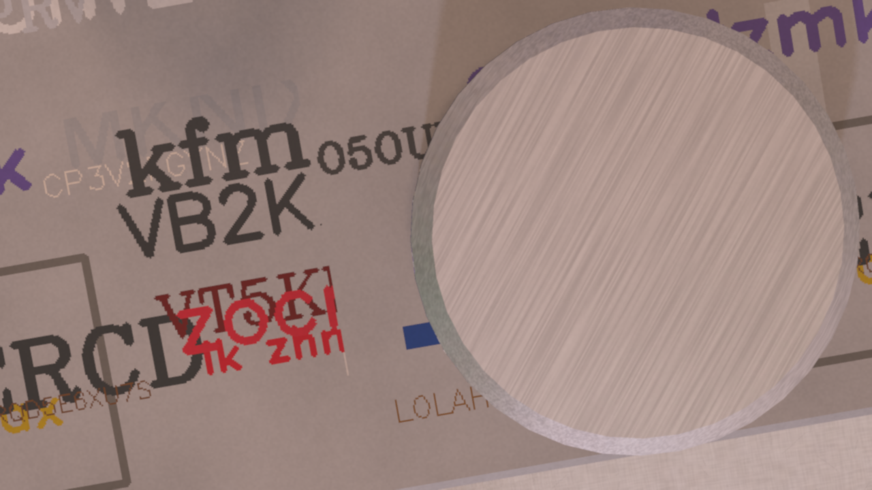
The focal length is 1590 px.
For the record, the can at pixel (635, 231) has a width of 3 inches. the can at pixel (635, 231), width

3 inches

